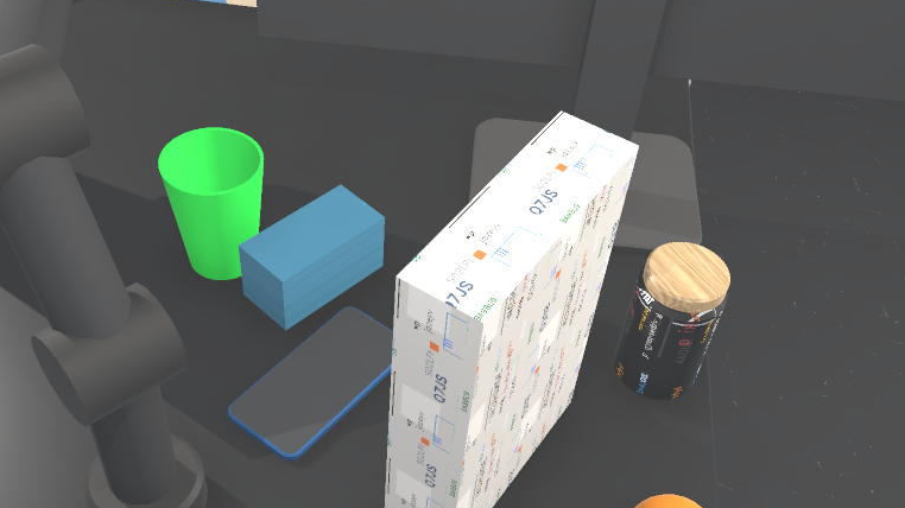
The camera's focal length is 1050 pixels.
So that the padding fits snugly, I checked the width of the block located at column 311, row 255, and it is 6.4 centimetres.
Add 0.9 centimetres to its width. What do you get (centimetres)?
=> 7.3 centimetres
